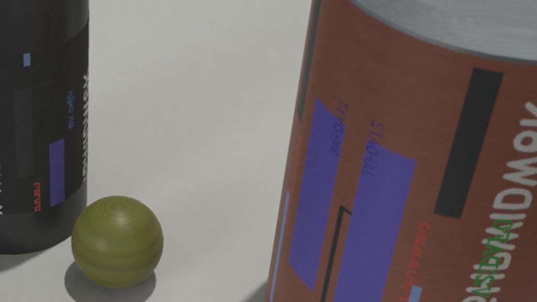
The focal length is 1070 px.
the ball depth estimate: 275 mm
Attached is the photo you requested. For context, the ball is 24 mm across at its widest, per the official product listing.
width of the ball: 24 mm
